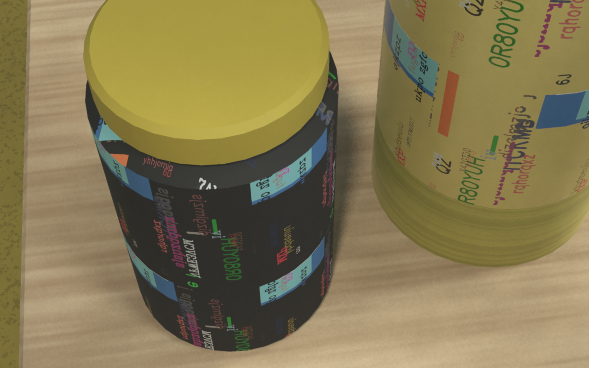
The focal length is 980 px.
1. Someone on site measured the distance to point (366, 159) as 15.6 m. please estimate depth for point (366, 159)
I think there's been a mix-up: it looks like 15.6 inches, not 15.6 m.
